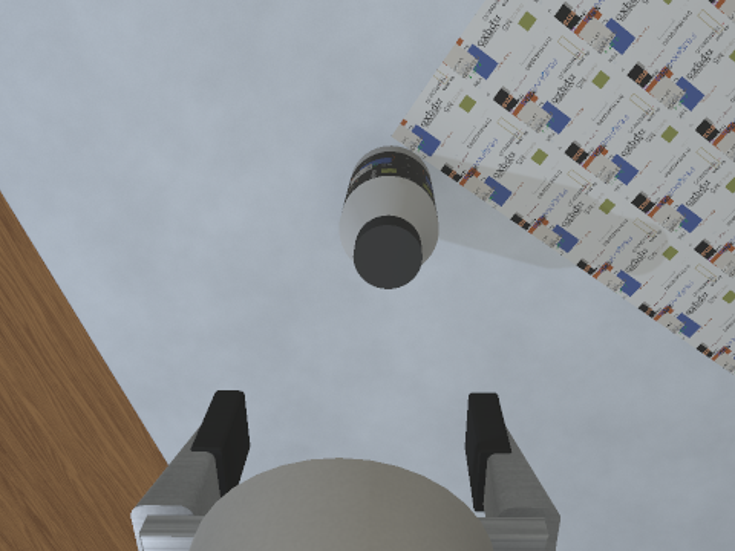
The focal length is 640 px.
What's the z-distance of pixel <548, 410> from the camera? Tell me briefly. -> The scene depth at pixel <548, 410> is 43.8 cm.
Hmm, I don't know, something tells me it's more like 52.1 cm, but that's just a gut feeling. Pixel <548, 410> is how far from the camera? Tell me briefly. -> The distance from the camera to pixel <548, 410> is 43.8 cm.
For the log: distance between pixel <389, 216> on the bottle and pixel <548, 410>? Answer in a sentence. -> As the crow flies, pixel <389, 216> on the bottle to pixel <548, 410> is 23.1 cm.
